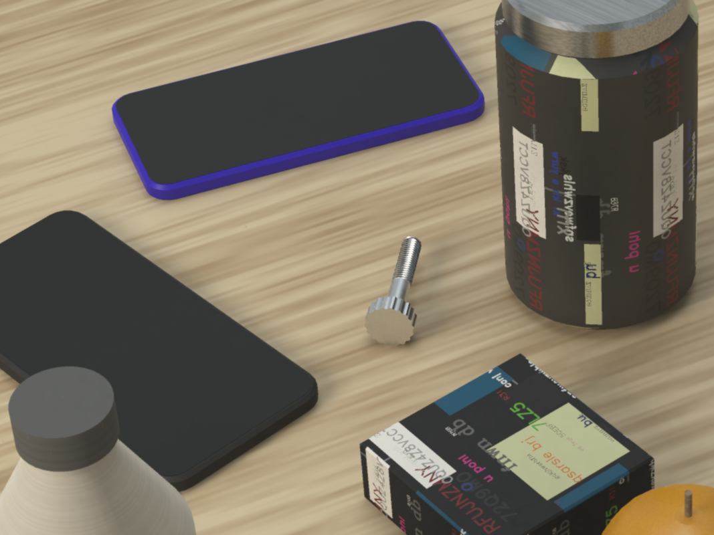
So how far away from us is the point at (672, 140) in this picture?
102.7 centimetres
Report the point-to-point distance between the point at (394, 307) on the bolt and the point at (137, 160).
15.7 centimetres
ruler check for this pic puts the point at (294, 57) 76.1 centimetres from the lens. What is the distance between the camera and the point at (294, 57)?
76.1 centimetres
